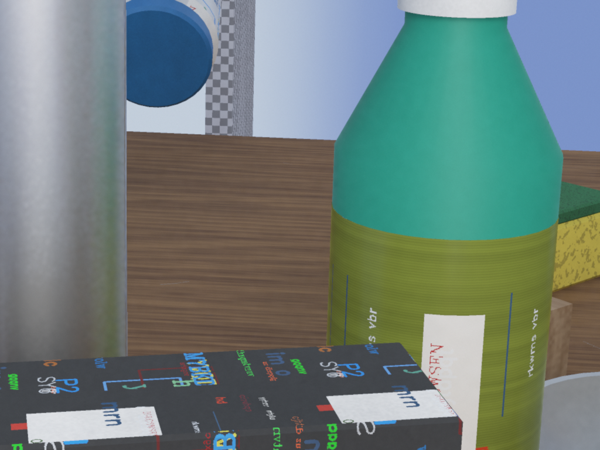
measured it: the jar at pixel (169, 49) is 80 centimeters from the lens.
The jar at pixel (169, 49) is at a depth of 80 centimeters.
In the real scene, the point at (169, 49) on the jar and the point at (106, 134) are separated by 48 centimeters, point to point.
